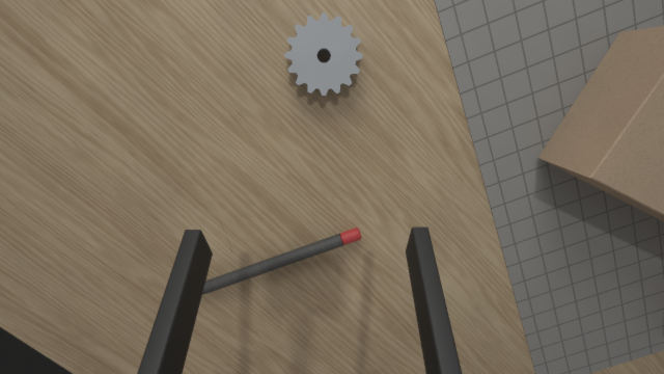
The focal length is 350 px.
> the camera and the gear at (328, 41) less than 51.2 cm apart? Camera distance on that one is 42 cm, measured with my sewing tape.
yes
